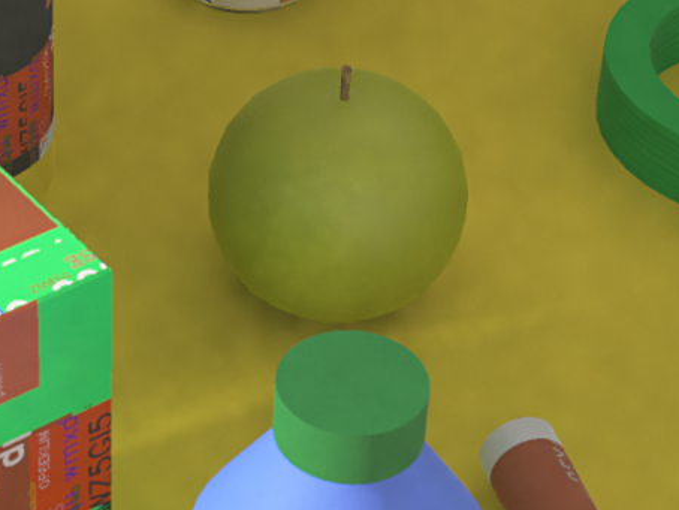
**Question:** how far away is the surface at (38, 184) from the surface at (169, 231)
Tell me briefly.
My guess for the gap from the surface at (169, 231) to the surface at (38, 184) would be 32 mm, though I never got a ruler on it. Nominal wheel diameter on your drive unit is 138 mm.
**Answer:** Roughly 41 mm.

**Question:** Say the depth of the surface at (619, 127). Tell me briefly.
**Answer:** Around 793 mm.

